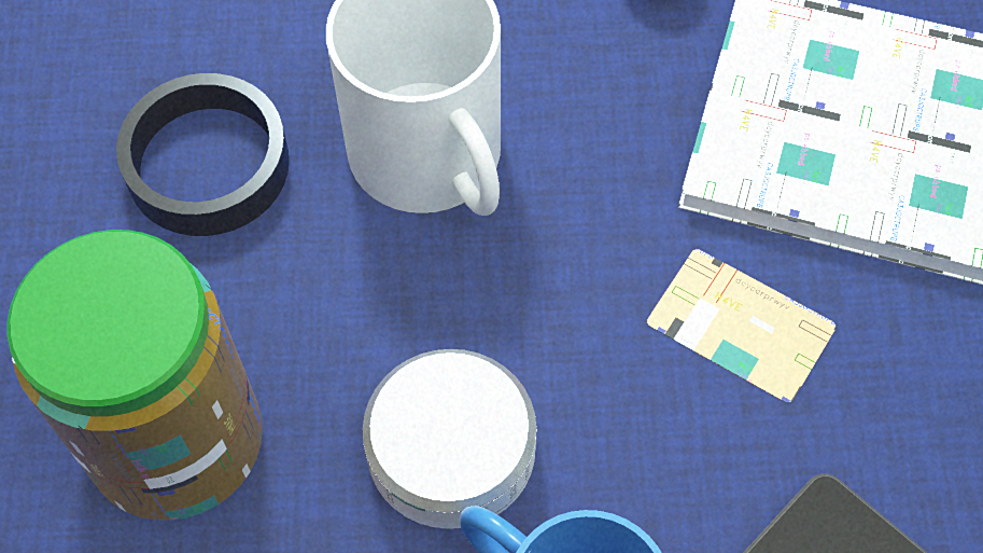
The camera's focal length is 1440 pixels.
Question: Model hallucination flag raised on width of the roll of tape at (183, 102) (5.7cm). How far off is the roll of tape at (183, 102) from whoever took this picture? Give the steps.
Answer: Real size: about 9.0 cm
Edges: (122, 176), (283, 132)
Size in pixels = sqrt((283 - 122)^2 + (176 - 132)^2) = 167 px
Distance from the camera = focal length * real size / size in pixels = 1440 * 9.0 / 167 = 77.6 cm
